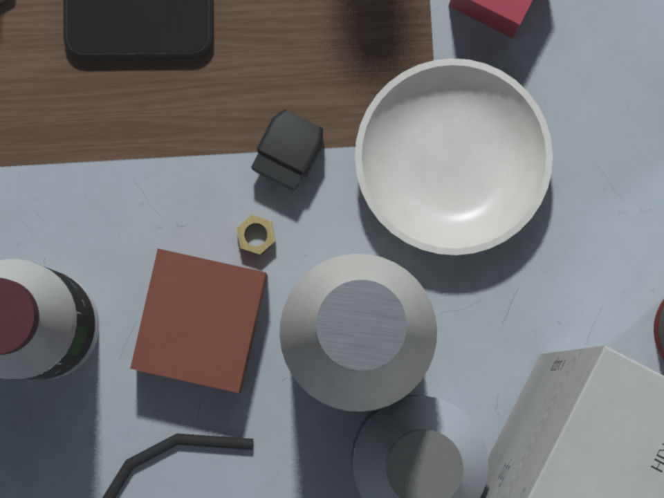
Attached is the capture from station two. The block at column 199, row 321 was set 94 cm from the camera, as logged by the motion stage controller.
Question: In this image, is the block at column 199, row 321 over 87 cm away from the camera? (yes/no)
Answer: yes

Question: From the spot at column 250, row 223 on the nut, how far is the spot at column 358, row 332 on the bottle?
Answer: 27.1 cm

